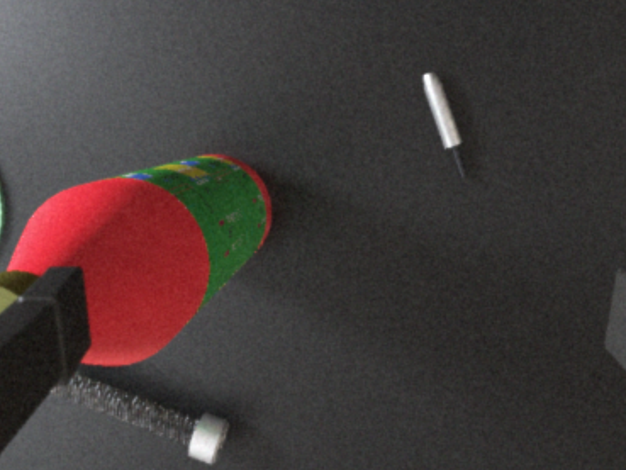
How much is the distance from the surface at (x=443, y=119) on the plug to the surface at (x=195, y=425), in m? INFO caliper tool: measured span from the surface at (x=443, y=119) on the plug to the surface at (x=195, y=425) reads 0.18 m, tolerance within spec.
0.18 m
